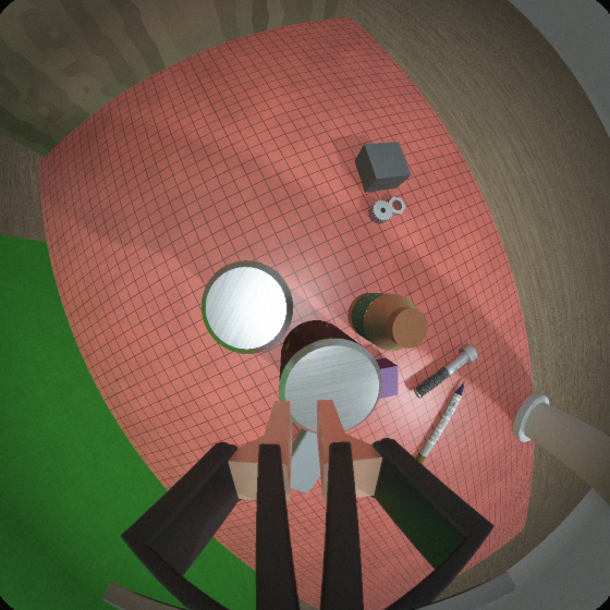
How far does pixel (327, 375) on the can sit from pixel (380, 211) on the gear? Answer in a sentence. The segment joining pixel (380, 211) on the gear and pixel (327, 375) on the can has a length of 18.3 cm.
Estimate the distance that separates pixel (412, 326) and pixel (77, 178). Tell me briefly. The 3D distance between pixel (412, 326) and pixel (77, 178) comes to 45 cm.
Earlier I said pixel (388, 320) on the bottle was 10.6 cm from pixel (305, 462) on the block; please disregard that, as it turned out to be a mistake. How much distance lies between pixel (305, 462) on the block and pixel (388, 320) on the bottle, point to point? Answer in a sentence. From pixel (305, 462) on the block to pixel (388, 320) on the bottle it is 19.4 cm.
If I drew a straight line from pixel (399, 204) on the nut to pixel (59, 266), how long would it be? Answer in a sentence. The vector from pixel (399, 204) on the nut to pixel (59, 266) has a length of 45.4 cm.
